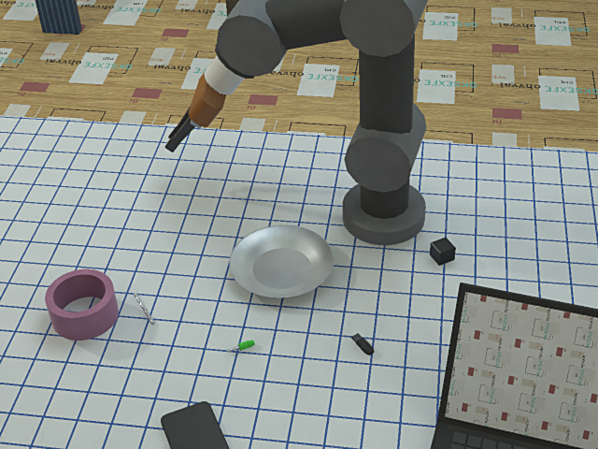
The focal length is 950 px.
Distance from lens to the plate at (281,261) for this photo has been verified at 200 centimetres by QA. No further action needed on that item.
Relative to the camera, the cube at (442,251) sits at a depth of 196 centimetres.
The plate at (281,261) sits 200 centimetres from the camera.
